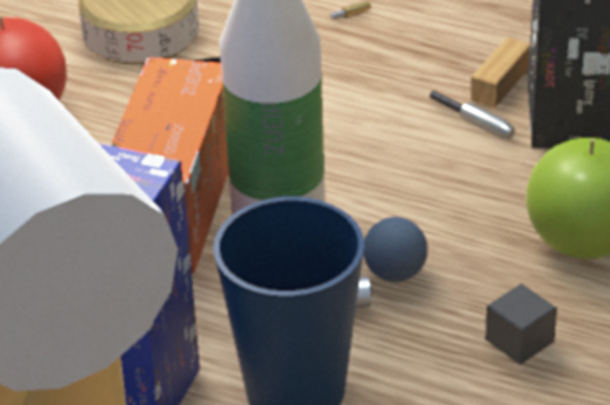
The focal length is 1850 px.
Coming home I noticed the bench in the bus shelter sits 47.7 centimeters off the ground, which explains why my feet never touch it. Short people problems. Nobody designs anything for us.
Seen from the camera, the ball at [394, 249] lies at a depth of 110.9 centimeters.
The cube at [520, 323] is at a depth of 106.2 centimeters.
